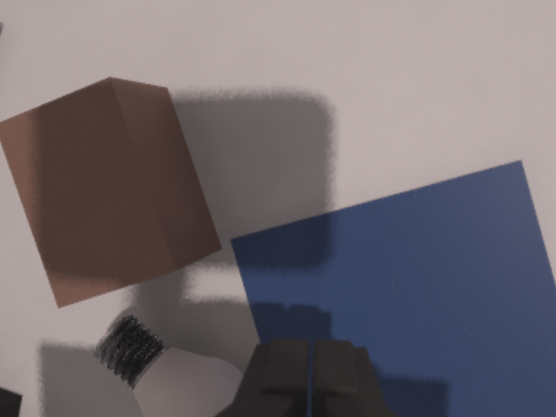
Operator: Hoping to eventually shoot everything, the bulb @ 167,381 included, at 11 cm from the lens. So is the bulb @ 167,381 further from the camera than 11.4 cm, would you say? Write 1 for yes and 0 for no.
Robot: 1
